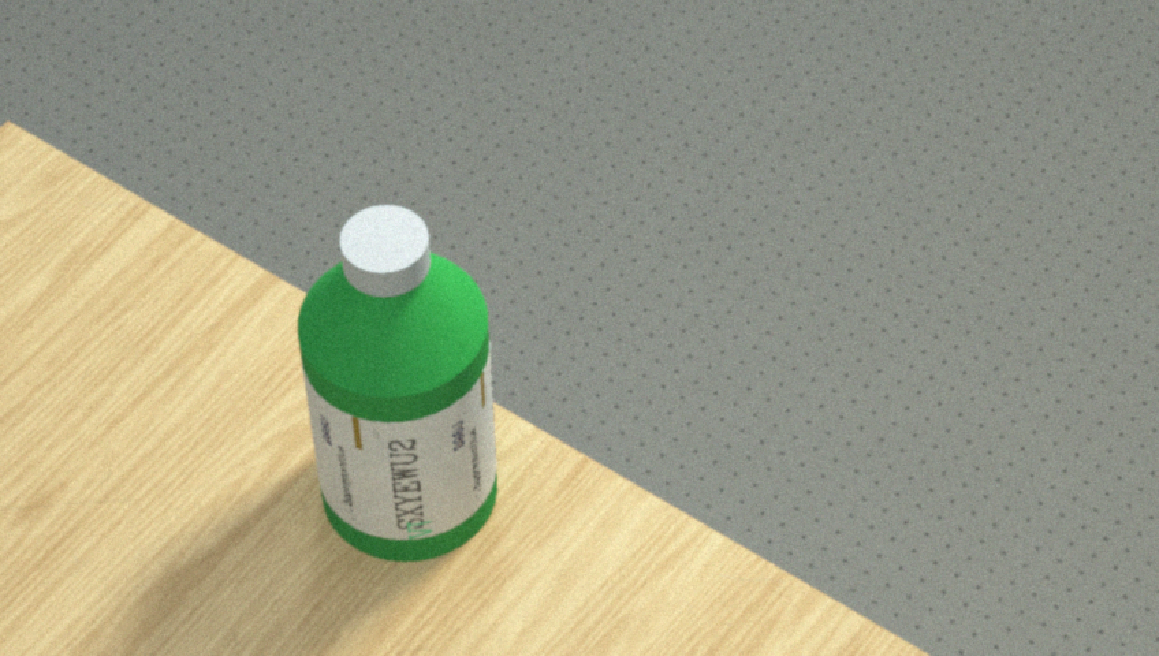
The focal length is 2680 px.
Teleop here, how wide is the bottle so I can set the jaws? 6.6 centimeters
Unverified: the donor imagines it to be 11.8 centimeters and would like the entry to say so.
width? 6.6 centimeters
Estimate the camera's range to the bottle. 92.4 centimeters
